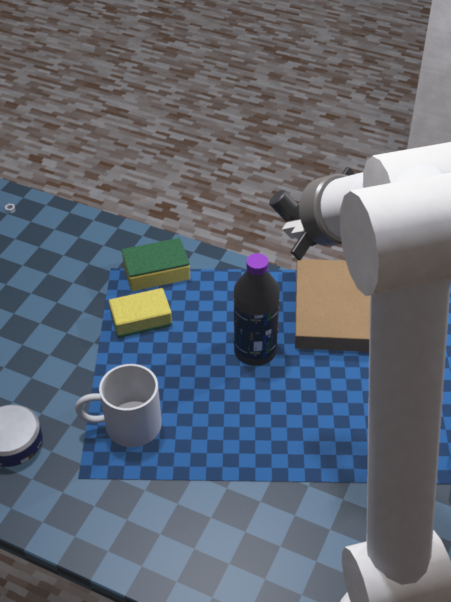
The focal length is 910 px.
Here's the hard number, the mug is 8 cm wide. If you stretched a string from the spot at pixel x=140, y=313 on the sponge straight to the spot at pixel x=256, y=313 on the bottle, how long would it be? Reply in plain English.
I get 15 cm.
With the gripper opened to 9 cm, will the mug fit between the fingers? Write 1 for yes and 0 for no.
1
